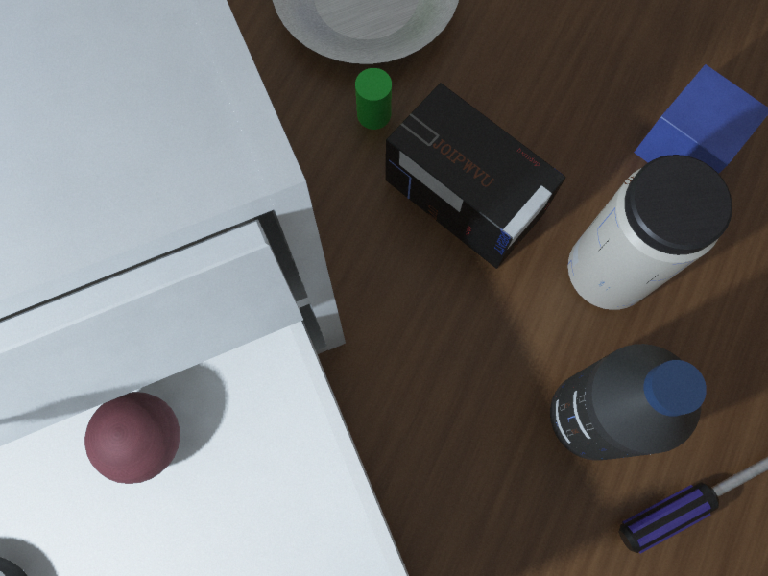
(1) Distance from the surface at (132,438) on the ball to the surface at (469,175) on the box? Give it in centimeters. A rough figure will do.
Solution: Roughly 30 cm in a straight line.
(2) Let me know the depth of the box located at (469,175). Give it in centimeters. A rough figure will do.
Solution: Looks like 53 cm.
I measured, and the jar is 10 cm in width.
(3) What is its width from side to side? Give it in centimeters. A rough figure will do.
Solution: 10 cm, going by the figure you gave.
